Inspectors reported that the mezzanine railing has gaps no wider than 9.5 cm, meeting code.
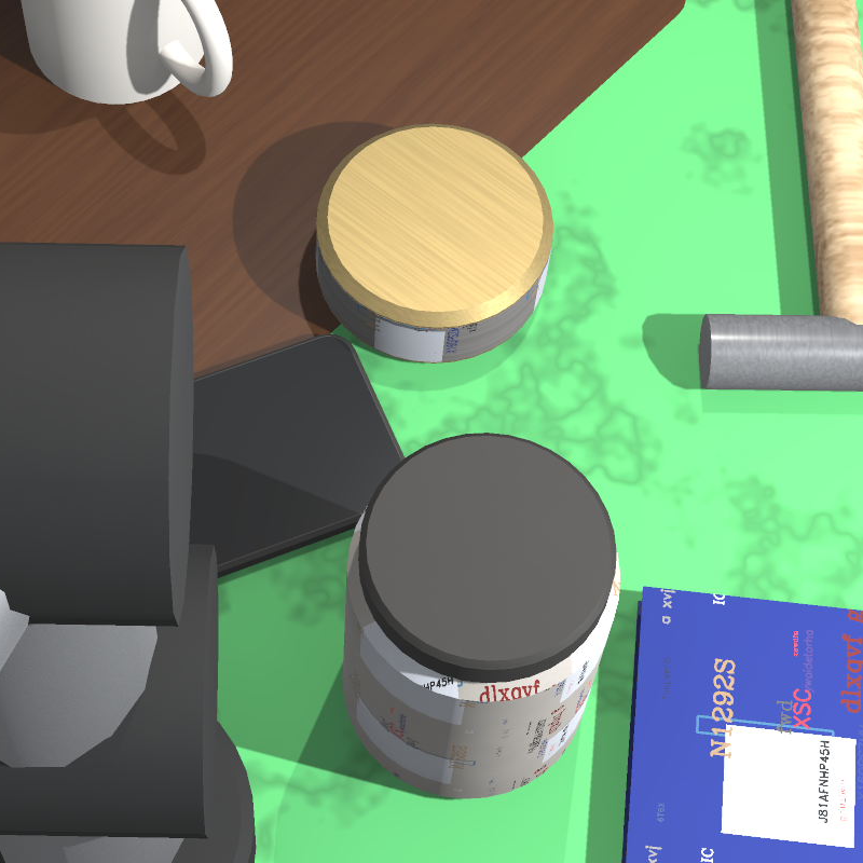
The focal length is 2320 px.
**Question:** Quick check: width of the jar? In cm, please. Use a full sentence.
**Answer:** Edge to edge, the jar spans 7.9 cm.

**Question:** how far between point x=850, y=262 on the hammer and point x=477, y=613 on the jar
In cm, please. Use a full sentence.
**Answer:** Taking depth into account, point x=850, y=262 on the hammer and point x=477, y=613 on the jar are 24.6 cm apart.

